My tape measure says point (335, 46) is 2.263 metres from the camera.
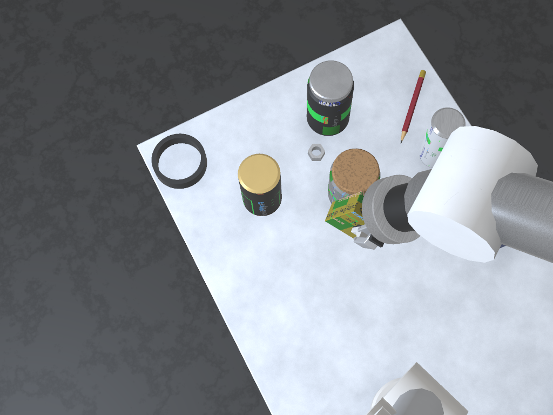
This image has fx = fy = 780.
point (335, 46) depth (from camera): 2.263 metres
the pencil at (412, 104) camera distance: 1.263 metres
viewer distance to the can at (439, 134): 1.123 metres
